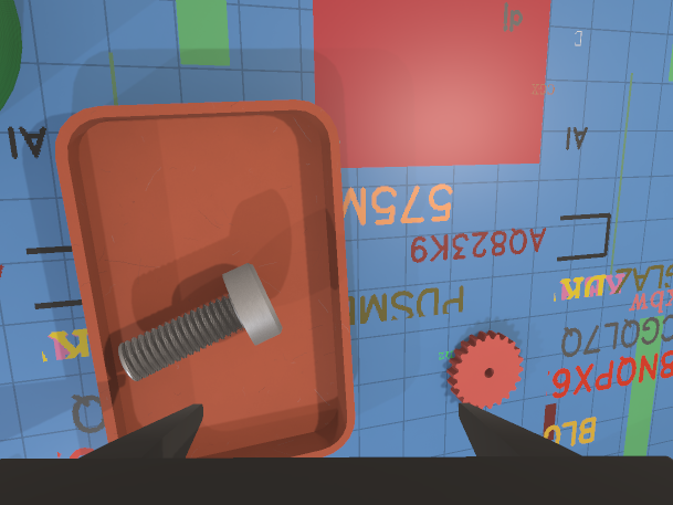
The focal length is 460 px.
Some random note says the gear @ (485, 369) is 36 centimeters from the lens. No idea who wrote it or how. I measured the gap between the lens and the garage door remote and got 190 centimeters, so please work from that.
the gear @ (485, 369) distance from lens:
29 centimeters.
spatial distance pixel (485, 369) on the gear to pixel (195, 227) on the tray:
19 centimeters.
